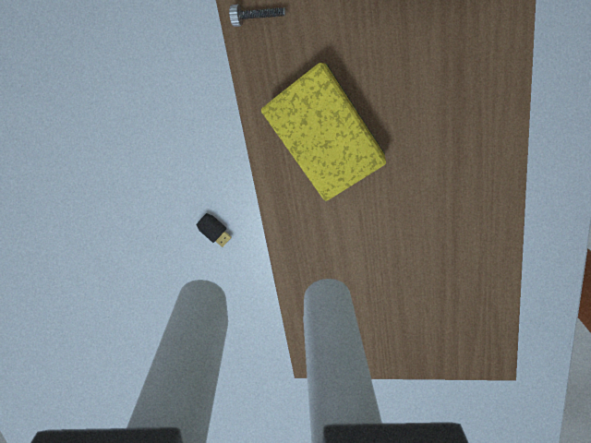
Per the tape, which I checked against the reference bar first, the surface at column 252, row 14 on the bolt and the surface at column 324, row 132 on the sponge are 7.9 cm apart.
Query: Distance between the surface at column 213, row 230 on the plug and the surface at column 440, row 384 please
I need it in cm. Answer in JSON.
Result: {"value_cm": 21.4}
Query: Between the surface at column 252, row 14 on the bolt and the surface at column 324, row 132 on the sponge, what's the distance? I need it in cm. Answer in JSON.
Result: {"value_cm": 7.9}
